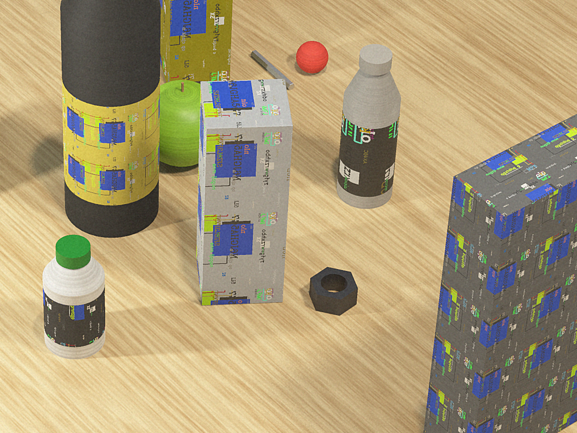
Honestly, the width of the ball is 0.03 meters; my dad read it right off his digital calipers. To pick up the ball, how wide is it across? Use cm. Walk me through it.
Actual size = 3.0 cm (your figure)
No estimate is needed, so the answer is 3.0 cm.
